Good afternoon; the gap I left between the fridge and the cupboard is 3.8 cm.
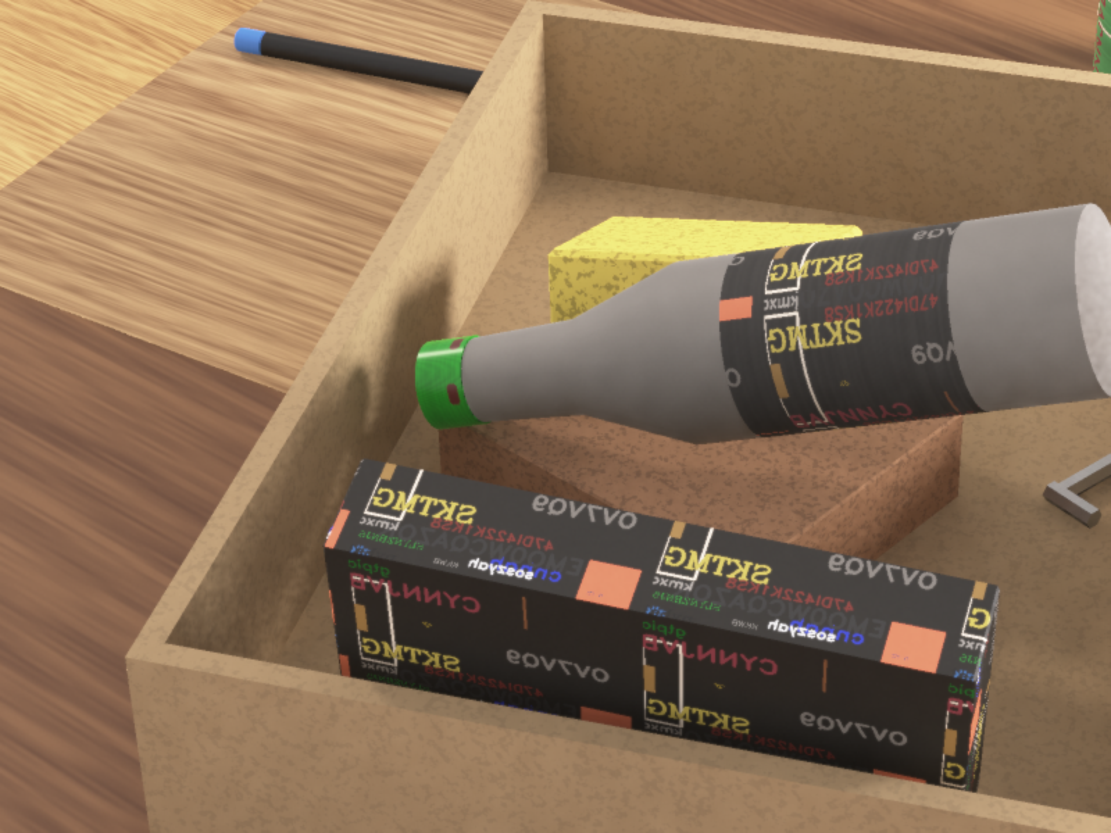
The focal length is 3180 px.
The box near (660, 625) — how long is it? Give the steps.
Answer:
Distance from the camera ~ 89.6 cm
Endpoints: (326, 561), (988, 694)
Size in the image = sqrt((988 - 326)**2 + (694 - 561)**2) = 675 px
Actual size = distance from the camera * size in the image / focal length = 89.6 * 675 / 3180 = 19.0 cm
